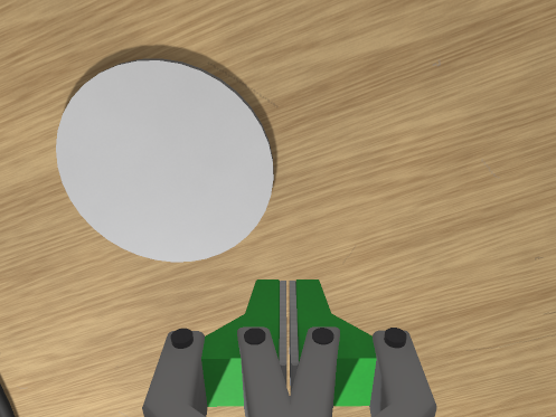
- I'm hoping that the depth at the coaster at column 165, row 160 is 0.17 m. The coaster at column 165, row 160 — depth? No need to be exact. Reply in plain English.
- Looks like 0.19 m.
